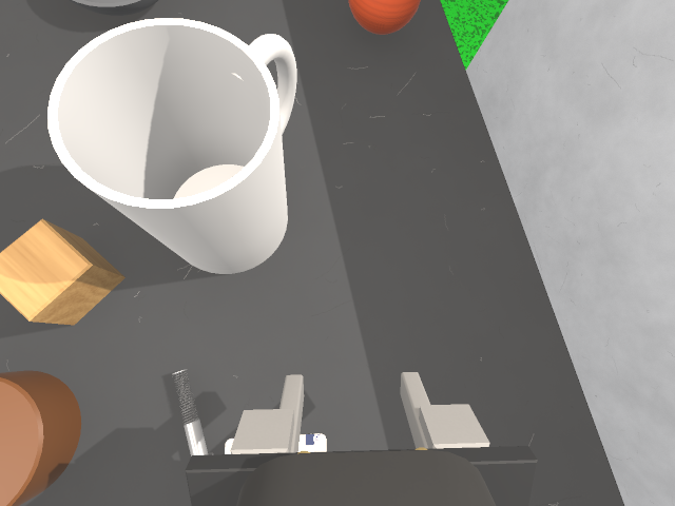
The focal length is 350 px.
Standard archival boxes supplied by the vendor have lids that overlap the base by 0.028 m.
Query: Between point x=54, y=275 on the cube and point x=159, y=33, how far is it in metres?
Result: 0.12 m
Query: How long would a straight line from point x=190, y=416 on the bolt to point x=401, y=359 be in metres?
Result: 0.119 m
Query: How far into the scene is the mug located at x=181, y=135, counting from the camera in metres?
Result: 0.182 m
